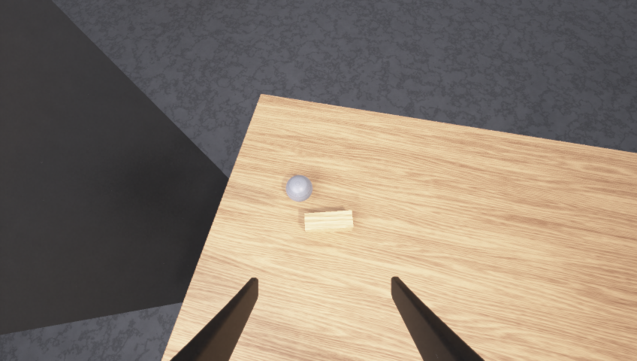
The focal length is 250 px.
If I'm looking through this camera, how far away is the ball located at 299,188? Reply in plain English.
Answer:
The ball located at 299,188 sits 36.8 cm from the camera.
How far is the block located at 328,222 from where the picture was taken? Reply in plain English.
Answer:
The range from the camera to the block located at 328,222 is 35.9 cm.
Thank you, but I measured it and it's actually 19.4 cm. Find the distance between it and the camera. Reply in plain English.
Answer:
The z-distance from the camera to the block located at 328,222 is 19.4 cm.
